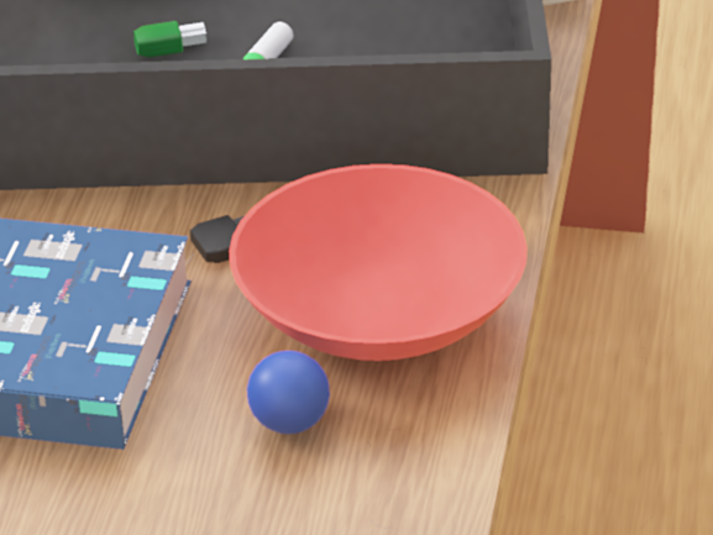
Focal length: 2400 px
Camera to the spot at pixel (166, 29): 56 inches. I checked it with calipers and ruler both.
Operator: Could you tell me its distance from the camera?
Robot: It's 56 inches away.
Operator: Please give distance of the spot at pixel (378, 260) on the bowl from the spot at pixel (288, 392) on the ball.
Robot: Straight line: 6 inches.
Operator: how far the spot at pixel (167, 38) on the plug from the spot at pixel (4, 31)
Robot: 4 inches
